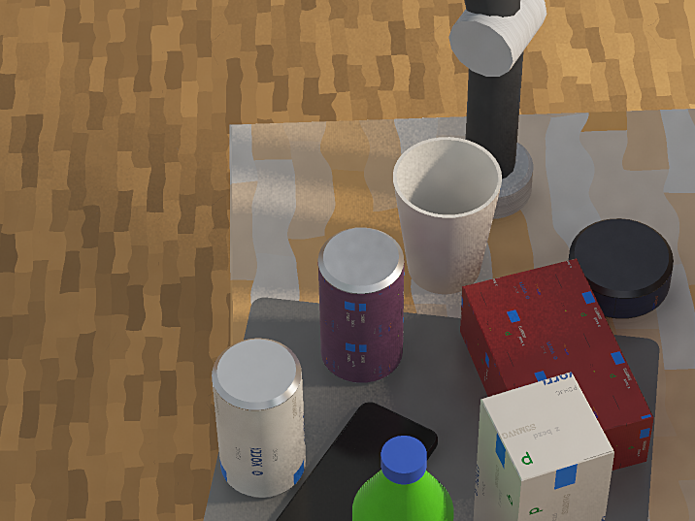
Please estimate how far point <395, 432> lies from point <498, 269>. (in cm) ~19 cm
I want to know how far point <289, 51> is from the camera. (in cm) ~297 cm
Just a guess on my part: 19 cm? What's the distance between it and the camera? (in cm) ~297 cm
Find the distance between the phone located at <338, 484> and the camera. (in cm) ~167 cm
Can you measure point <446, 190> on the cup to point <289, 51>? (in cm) ~120 cm
